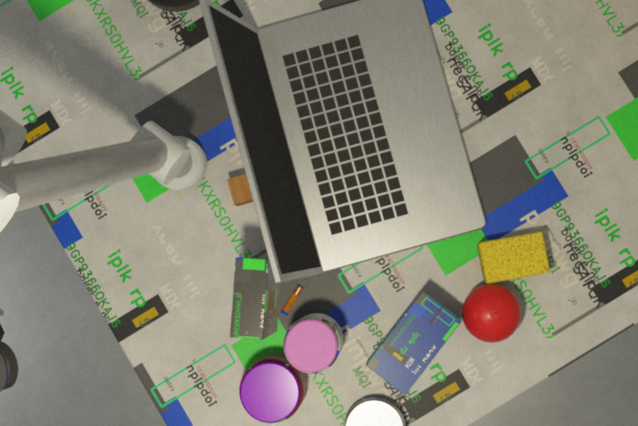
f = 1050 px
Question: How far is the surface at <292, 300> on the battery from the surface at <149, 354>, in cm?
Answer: 21.6 centimeters

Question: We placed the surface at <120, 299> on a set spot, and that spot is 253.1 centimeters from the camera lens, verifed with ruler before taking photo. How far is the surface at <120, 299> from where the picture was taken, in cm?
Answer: 253.1 centimeters

